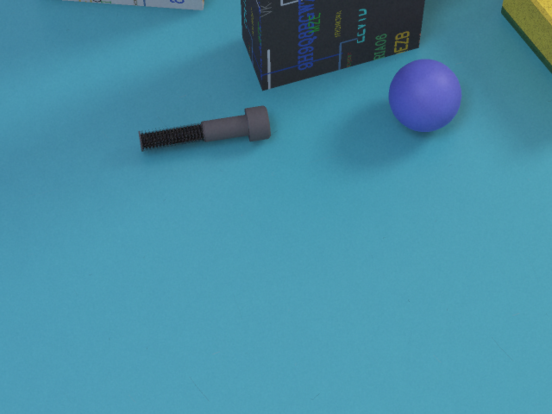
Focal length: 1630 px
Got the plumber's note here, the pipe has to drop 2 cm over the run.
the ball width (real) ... 3.9 cm
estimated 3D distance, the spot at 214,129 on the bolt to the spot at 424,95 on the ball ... 11.6 cm
